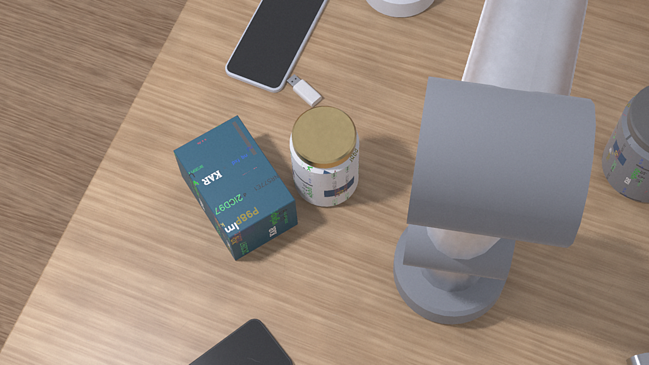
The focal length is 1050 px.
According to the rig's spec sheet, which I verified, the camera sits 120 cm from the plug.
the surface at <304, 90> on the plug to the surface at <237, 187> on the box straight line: 17.2 cm
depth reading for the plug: 120 cm
